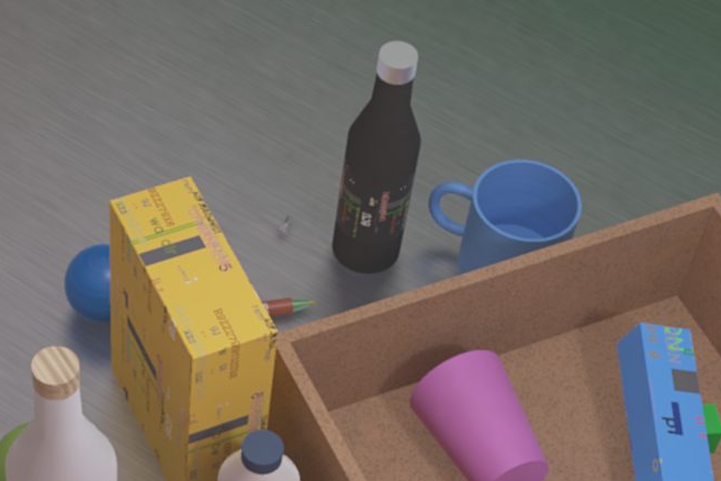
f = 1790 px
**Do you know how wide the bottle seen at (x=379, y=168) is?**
0.06m

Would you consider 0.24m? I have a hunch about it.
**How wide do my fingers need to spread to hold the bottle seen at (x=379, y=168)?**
0.06m

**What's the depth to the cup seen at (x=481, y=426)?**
1.38m

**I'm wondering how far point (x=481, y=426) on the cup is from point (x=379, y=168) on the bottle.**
0.23m

